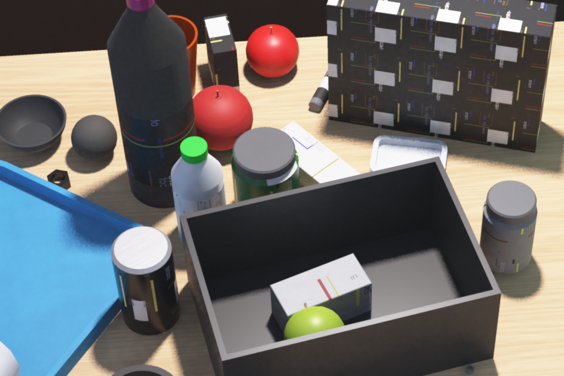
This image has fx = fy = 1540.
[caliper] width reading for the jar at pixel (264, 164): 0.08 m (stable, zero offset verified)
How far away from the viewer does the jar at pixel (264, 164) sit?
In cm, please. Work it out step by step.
Physical span ≈ 8.0 cm (given)
Edge pixels: (231, 166), (298, 160)
Span in pixels = sqrt((298 - 231)^2 + (166 - 160)^2) = 67 px
Depth = focal length * physical span / span in pixels = 1540 * 8.0 / 67 = 183.9 cm
